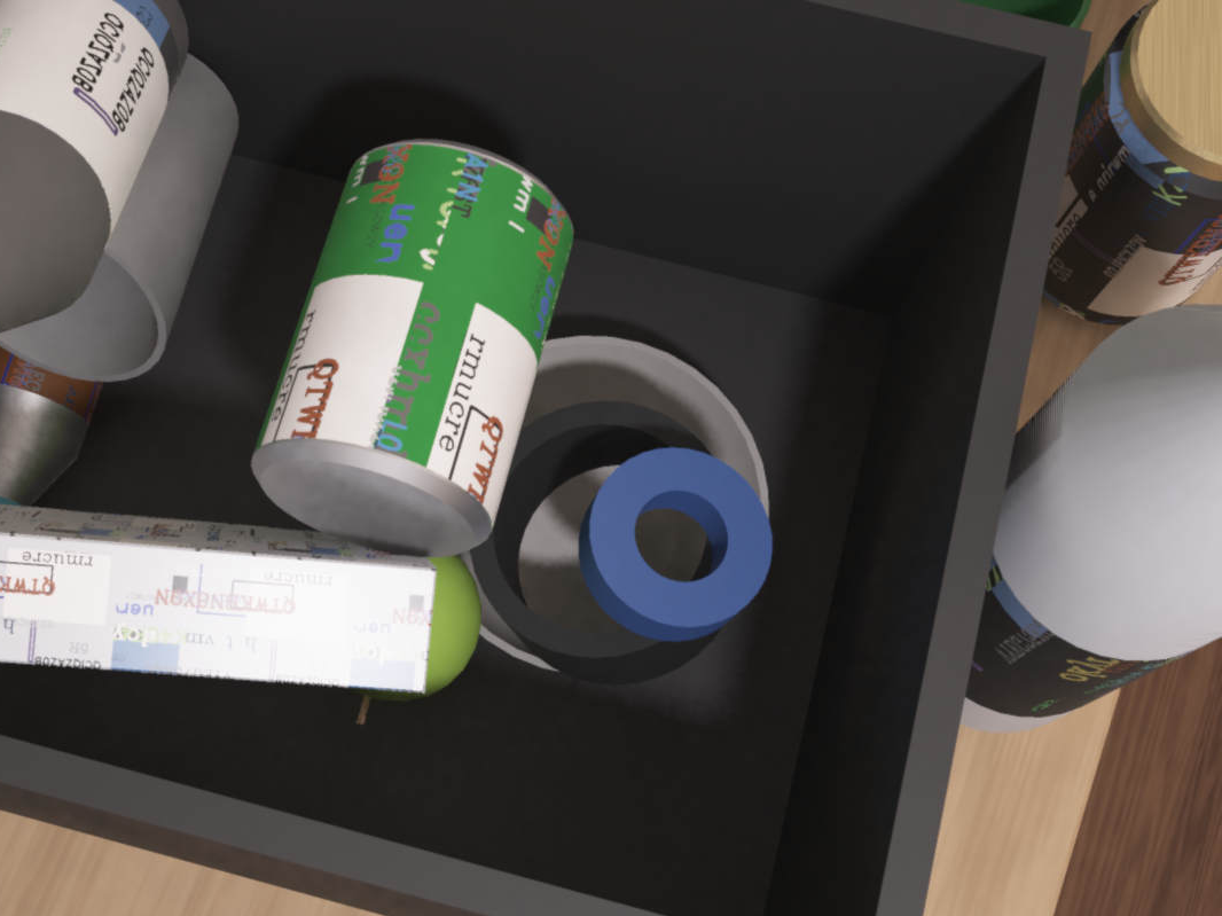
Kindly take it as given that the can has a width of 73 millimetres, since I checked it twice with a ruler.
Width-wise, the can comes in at 73 millimetres.
